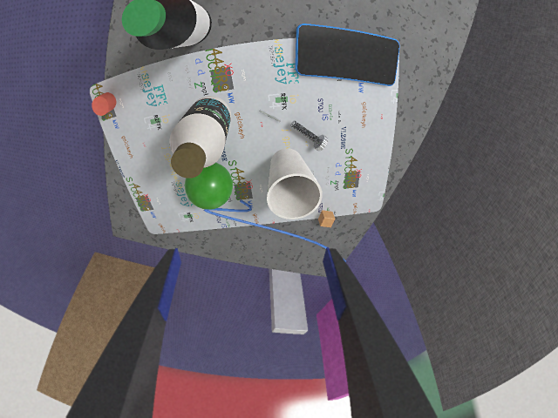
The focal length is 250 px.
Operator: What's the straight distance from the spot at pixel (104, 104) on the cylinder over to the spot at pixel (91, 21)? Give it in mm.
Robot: ~989 mm
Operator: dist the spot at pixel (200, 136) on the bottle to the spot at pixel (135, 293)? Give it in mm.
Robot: ~1654 mm
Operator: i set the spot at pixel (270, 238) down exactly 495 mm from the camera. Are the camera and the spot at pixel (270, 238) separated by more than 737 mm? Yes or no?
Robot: no
